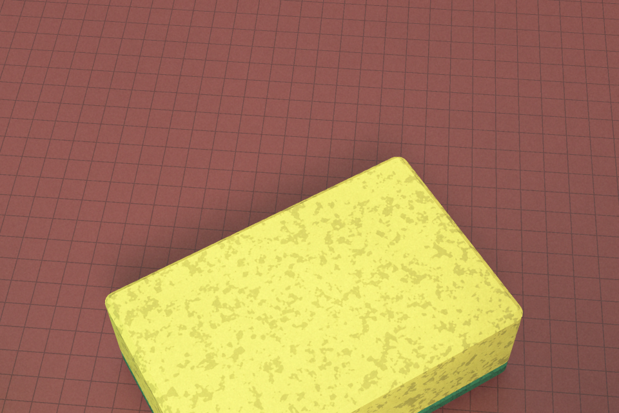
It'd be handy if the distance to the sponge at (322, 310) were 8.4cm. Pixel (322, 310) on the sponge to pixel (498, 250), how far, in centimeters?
8.8
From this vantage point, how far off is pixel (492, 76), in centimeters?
44.4
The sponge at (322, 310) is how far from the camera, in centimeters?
34
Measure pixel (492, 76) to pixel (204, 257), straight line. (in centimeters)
15.8
